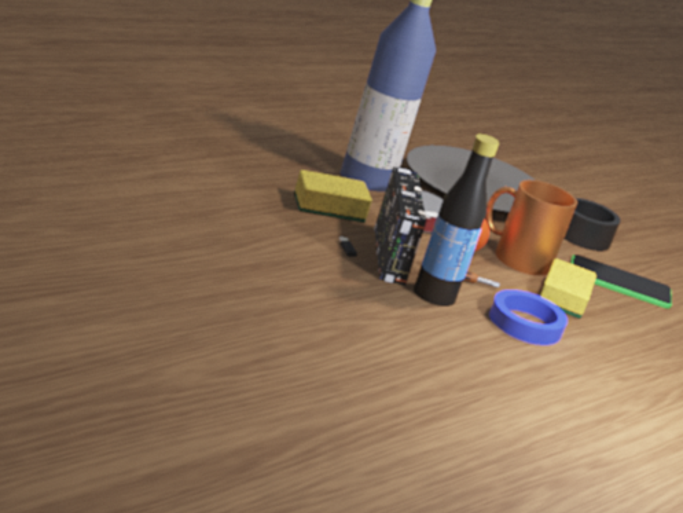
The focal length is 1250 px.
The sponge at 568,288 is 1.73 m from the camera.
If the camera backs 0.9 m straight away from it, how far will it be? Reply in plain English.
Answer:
It works out to 2.63 m.
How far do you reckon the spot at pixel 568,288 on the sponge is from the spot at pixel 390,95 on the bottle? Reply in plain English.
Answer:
I get 0.4 m.
